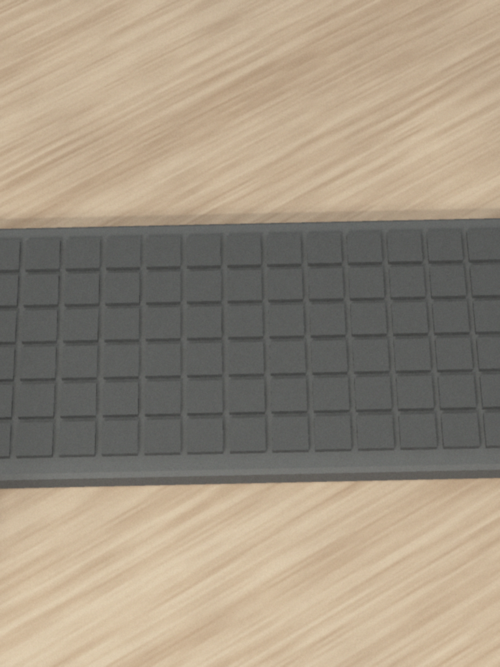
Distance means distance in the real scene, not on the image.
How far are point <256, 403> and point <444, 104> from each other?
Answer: About 20 cm.
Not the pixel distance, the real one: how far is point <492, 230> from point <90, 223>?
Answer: About 19.4 cm.
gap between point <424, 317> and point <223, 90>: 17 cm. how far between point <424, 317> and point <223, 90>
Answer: 17 cm.
